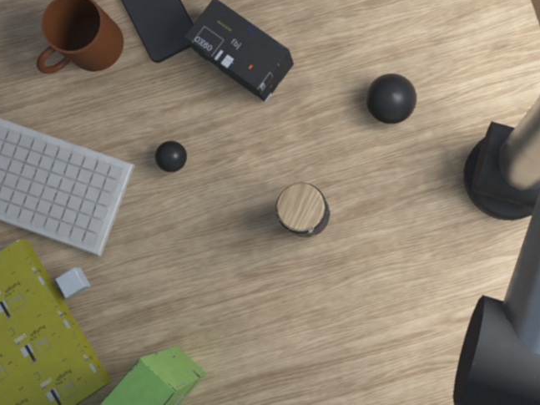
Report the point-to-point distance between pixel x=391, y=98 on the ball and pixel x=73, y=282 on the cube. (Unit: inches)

18.8in

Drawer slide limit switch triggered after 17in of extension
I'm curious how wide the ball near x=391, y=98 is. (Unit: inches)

2.5in

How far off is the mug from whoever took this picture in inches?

48.2in

